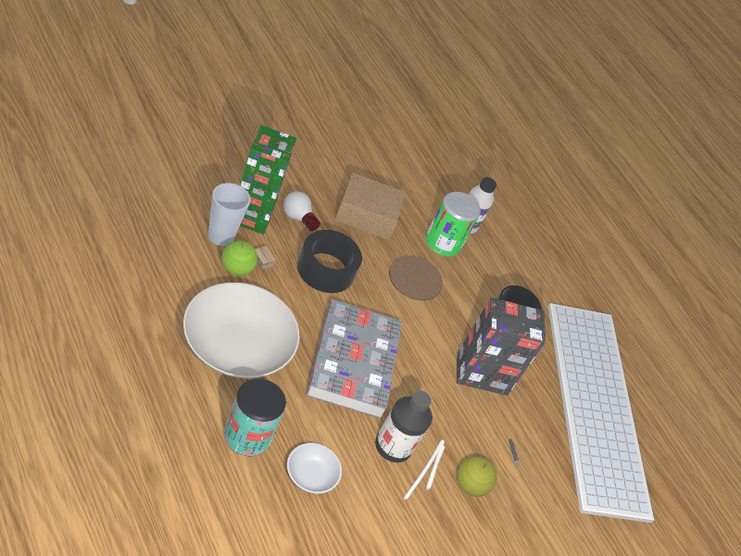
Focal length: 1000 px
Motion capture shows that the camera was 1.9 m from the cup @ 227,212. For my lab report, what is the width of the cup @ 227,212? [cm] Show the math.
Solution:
Distance ≈ 190.0 cm (given)
Edges: (210, 212), (242, 216)
Size in the image = √((242 − 210)² + (216 − 212)²) = 32 px
Actual size = distance × size in the image ÷ focal length = 190.0 × 32 ÷ 1000 = 6.1 cm
